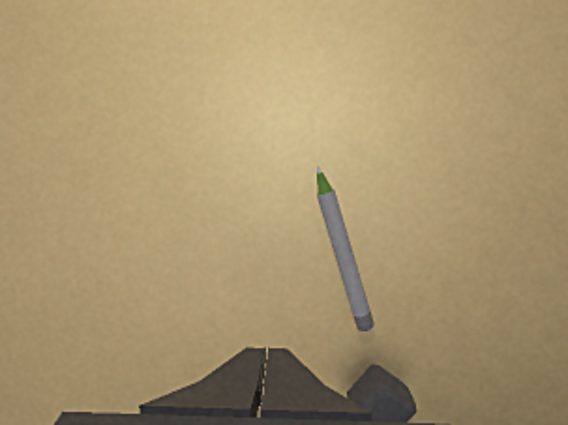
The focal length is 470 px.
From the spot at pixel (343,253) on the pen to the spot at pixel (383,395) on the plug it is 74 millimeters.
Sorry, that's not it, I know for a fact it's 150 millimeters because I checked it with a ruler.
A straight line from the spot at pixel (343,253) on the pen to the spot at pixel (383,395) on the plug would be 150 millimeters long.
